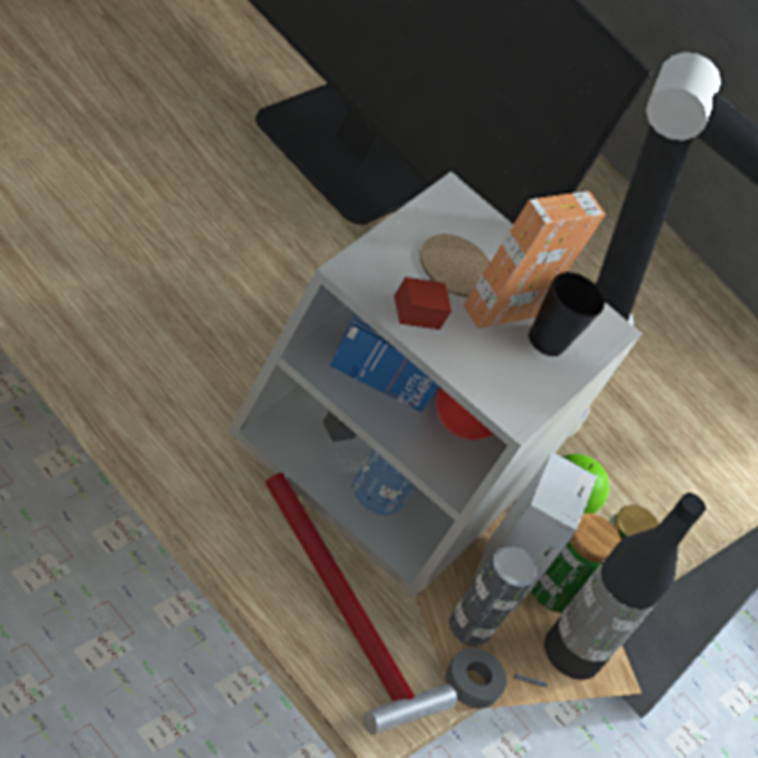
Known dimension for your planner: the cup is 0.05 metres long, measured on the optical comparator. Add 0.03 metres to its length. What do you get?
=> 0.08 metres.
